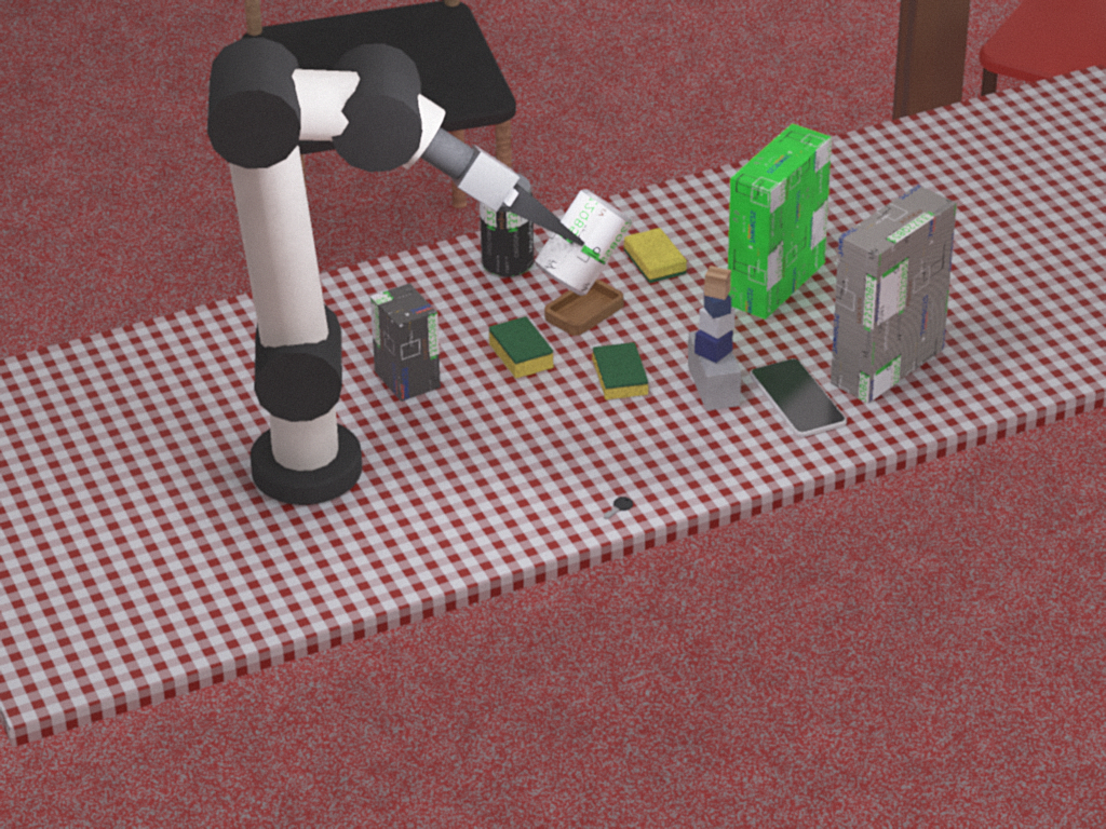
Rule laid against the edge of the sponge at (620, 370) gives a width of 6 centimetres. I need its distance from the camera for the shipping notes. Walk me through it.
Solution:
True size = 6.0 cm (given)
Edges: (598, 373), (643, 368)
Apparent size = sqrt((643 - 598)**2 + (373 - 368)**2) = 45 px
Focal length ~ 2980 px
Distance from the camera = focal length * true size / apparent size = 2980 * 6.0 / 45 = 397.3 cm
